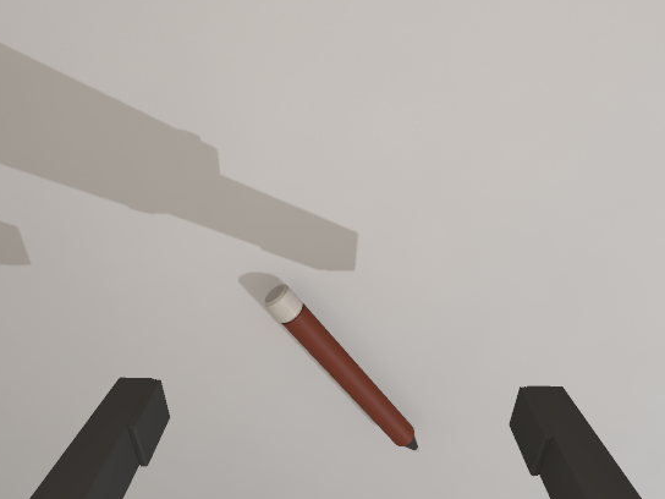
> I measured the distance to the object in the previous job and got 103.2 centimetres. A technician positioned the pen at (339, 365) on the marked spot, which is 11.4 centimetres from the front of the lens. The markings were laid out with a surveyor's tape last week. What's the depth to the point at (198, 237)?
10.4 centimetres from the camera.
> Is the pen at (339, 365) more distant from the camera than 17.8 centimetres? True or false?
false
